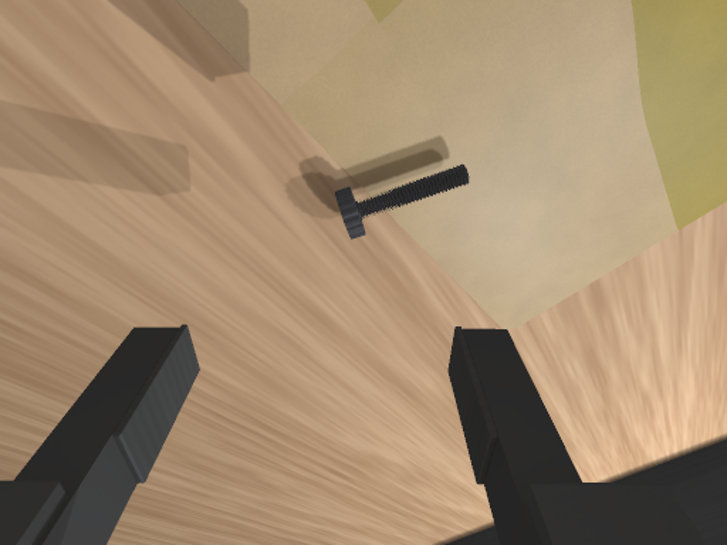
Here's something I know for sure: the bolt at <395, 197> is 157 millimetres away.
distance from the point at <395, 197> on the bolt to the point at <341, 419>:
185 millimetres
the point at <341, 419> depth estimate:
280 millimetres
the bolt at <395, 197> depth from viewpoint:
157 millimetres
